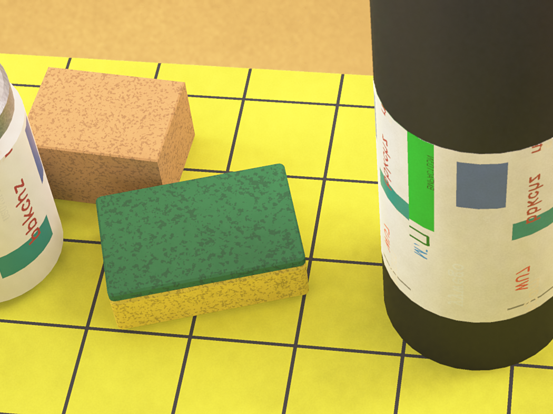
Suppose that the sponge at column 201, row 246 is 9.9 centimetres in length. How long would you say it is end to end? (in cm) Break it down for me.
Real size = 9.9 cm, as given
No estimate is needed, so the answer is 9.9 cm.
